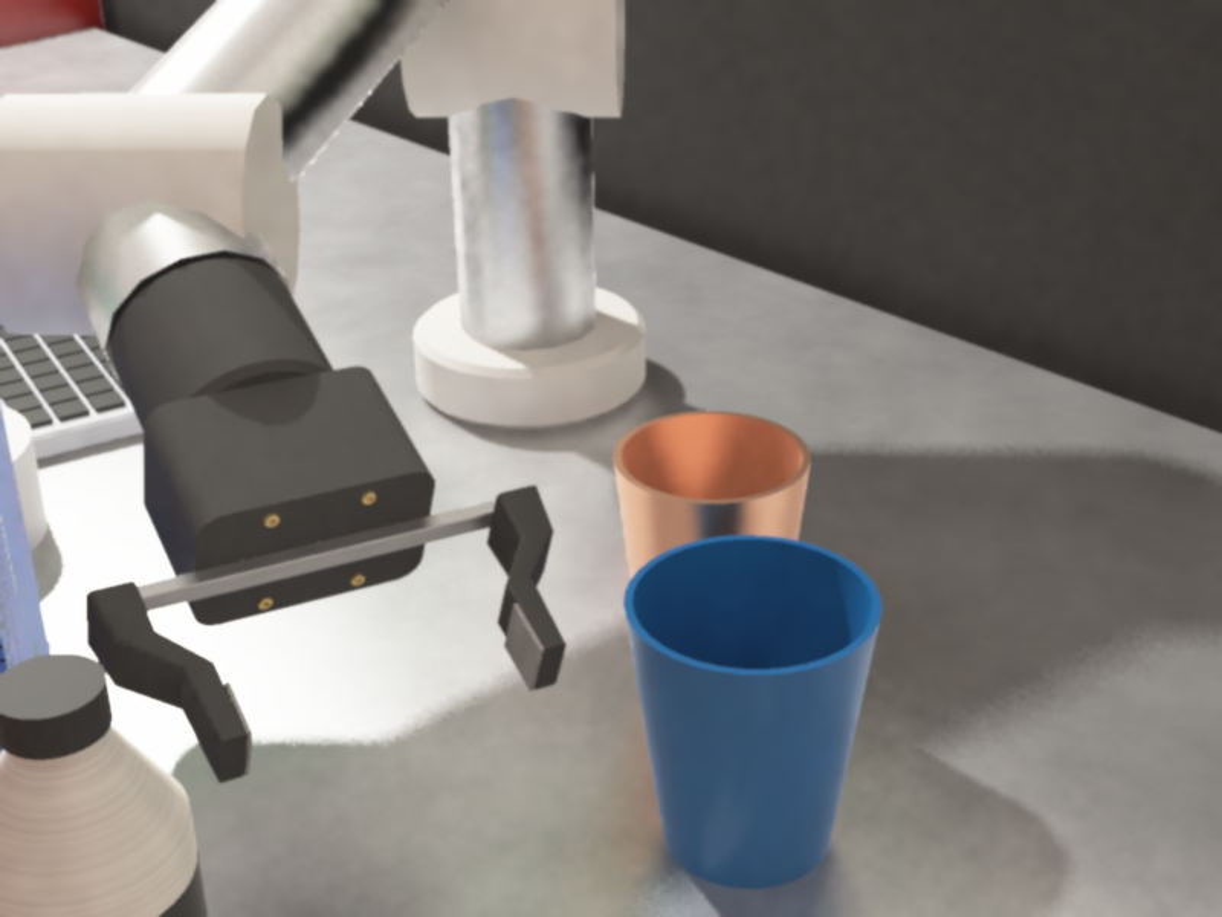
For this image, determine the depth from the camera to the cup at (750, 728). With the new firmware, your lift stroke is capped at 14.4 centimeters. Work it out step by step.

Actual size ≈ 12.1 cm
Opposite edges: (693, 873), (767, 537)
Size in the image = √((767 - 693)² + (873 - 537)²) = 344 px
Focal length ≈ 1810 px
Depth = focal length · actual size / size in the image = 1810 · 12.1 / 344 = 63.7 cm
